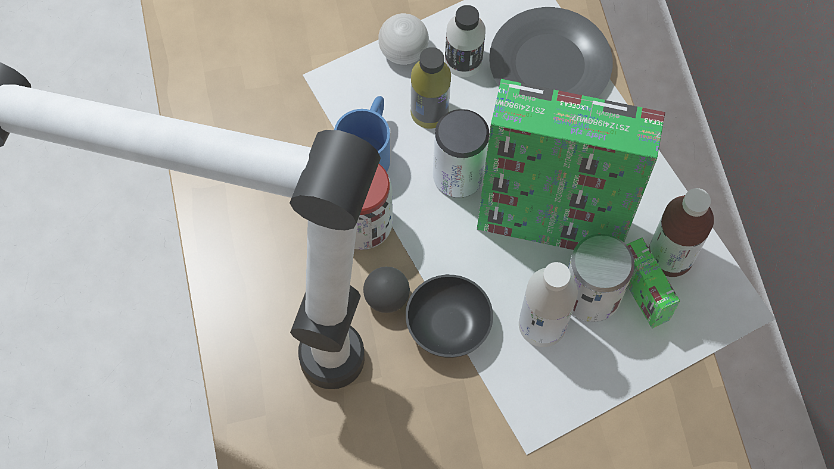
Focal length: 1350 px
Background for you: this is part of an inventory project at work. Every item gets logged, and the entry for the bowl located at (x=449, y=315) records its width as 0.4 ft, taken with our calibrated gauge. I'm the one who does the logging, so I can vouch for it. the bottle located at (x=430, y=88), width 0.2 ft.
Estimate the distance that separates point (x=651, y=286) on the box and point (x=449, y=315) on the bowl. 0.9 ft.
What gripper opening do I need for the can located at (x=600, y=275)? 0.3 ft.
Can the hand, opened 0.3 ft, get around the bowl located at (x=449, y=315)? No.
